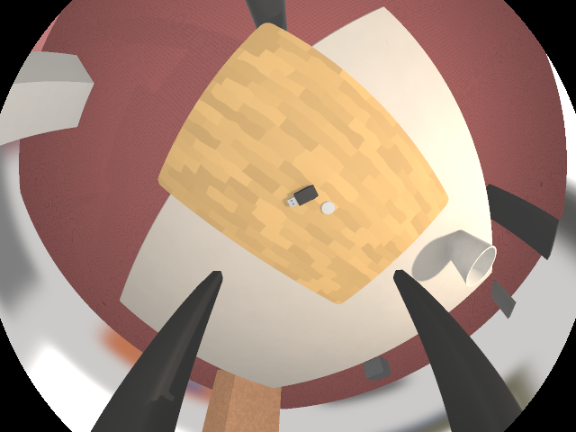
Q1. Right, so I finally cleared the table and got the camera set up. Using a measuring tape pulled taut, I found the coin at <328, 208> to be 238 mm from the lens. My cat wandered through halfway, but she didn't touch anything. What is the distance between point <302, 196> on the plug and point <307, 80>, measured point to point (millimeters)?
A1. 140 mm.

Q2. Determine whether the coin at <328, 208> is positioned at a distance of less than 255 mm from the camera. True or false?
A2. True.

